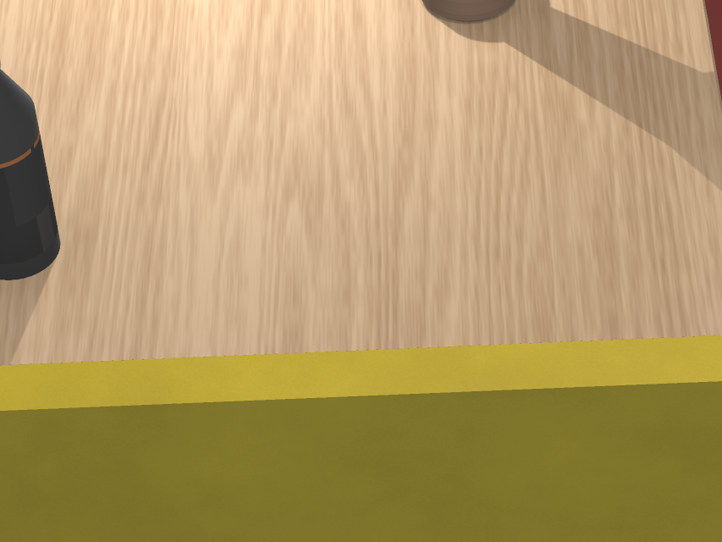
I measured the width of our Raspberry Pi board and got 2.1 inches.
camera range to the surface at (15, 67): 72 inches
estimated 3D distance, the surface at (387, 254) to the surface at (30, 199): 9 inches
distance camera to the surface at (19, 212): 65 inches
